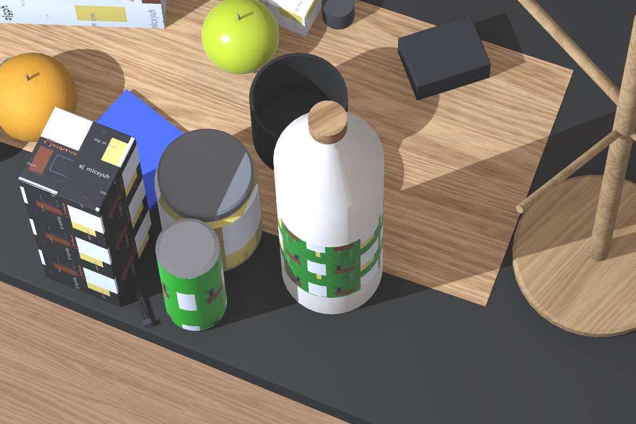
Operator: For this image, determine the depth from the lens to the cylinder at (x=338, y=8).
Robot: 2.52m
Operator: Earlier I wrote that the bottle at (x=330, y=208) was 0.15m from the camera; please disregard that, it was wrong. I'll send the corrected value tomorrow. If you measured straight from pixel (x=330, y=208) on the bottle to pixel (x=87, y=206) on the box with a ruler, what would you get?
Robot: 0.19m
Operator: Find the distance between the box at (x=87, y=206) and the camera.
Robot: 2.24m
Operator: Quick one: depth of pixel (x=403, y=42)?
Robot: 2.5m
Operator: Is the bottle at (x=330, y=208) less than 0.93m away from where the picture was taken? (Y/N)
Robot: N
